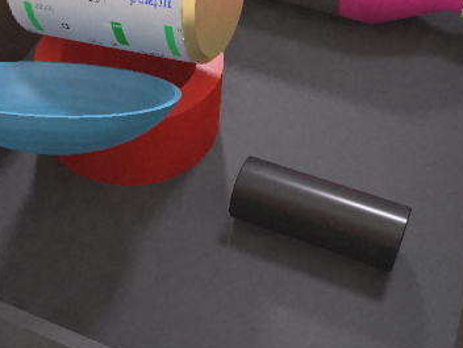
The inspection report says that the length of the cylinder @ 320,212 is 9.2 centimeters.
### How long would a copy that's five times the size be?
It works out to 46 centimeters.

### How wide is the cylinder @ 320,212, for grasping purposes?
3.5 centimeters

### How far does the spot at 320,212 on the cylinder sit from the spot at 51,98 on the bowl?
It comes to 16.3 centimeters.

